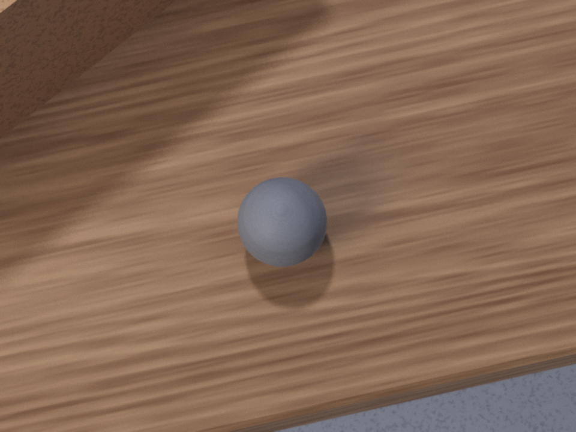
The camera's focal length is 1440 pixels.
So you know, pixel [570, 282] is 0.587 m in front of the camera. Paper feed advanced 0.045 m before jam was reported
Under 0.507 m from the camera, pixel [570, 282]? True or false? false
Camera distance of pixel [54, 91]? The depth is 0.607 m.
